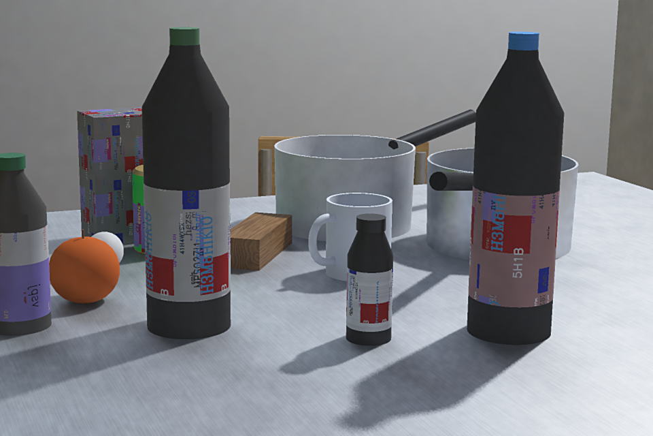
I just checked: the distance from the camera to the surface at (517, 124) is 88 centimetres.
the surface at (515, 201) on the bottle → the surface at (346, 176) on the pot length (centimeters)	34.1
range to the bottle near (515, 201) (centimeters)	89.3
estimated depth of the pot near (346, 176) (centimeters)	120.9
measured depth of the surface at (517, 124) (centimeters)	88
